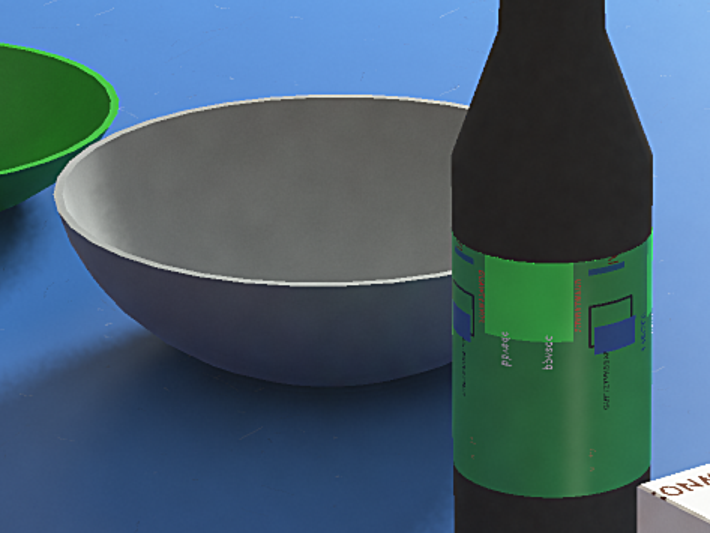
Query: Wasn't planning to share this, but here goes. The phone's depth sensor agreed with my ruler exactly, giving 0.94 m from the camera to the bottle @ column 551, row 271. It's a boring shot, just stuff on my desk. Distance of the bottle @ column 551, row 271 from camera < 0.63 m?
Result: No
